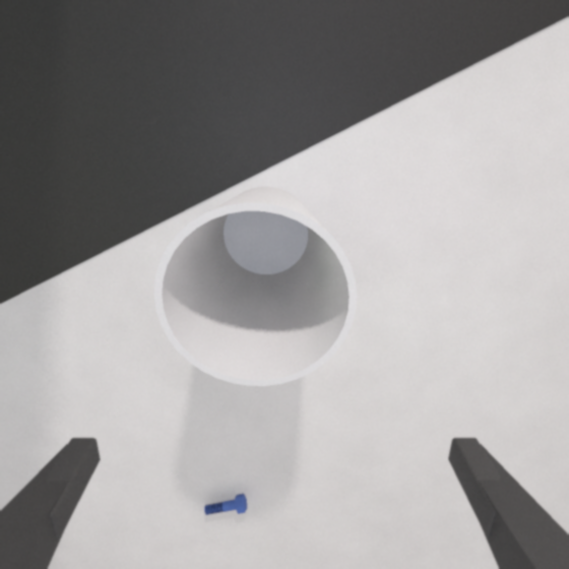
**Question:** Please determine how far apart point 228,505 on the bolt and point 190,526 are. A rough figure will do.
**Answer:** Looks like 5 centimetres.

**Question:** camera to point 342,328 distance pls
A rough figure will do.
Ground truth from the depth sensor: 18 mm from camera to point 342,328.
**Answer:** That 18 mm doesn't fit this picture. I'd estimate 18 centimetres.

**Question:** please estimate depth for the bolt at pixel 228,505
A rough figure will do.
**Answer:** About 34 centimetres from the camera.

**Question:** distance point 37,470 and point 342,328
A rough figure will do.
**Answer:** Around 30 centimetres, point to point.

